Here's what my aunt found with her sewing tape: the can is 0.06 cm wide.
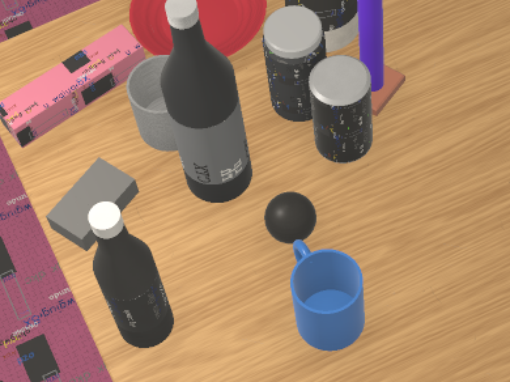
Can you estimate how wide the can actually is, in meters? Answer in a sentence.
About 0.06m, going by the photo. Is 0.06 cm a typo?
